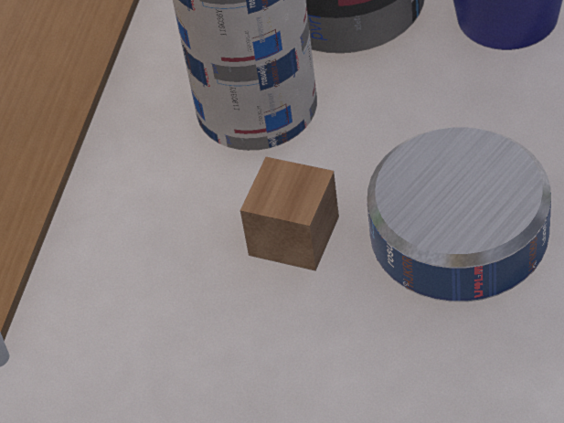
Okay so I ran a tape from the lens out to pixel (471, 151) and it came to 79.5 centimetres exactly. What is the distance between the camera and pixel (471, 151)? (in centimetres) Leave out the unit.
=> 79.5
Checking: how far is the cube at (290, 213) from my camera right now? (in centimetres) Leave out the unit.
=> 78.1
